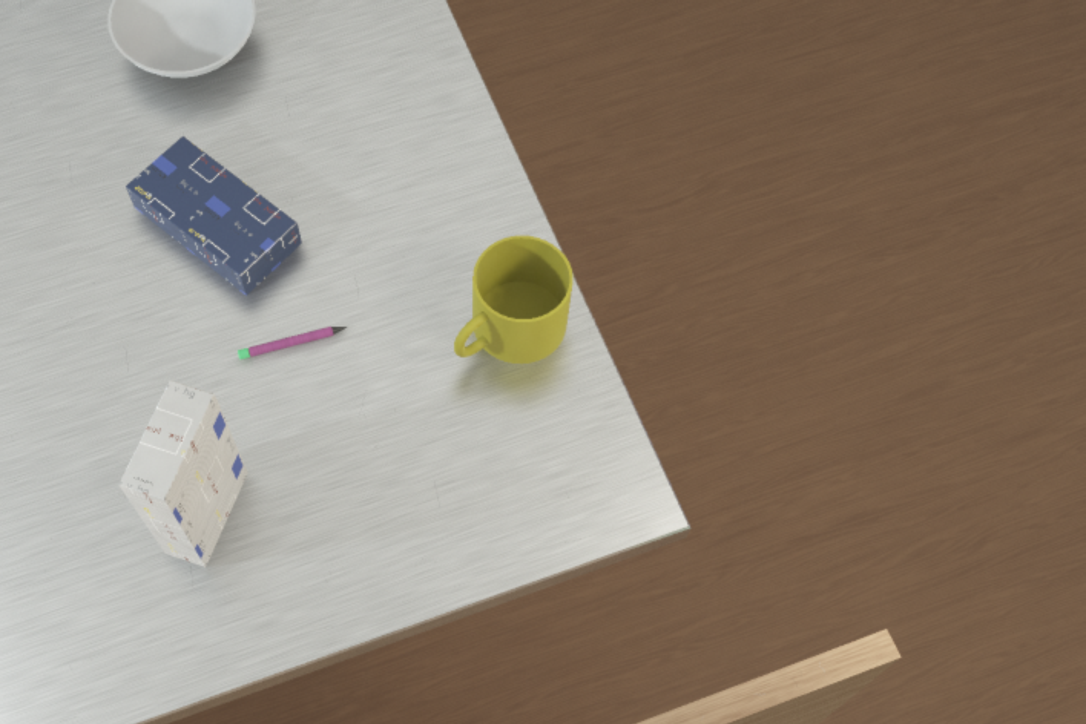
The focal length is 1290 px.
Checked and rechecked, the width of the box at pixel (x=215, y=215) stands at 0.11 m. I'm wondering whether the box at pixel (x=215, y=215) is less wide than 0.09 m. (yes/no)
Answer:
no
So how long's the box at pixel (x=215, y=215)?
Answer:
0.21 m.
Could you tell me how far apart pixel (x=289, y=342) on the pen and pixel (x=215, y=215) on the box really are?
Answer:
It comes to 0.19 m.
